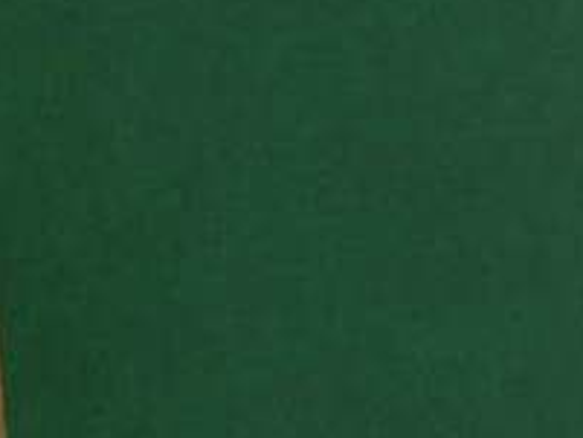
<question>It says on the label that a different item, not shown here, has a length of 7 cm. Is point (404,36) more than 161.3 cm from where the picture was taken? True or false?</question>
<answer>False</answer>
